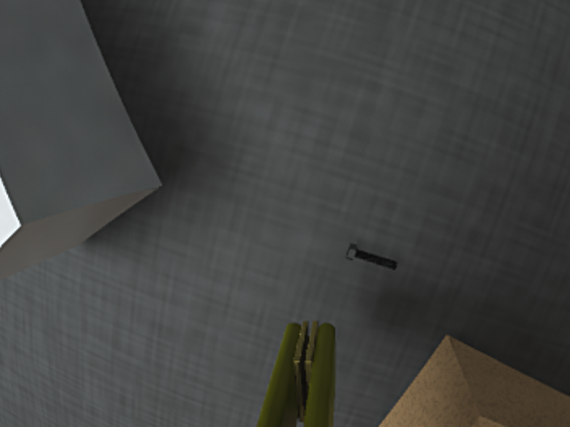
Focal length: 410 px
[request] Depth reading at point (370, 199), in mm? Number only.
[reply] 124
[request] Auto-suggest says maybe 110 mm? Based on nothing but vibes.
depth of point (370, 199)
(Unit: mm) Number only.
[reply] 124
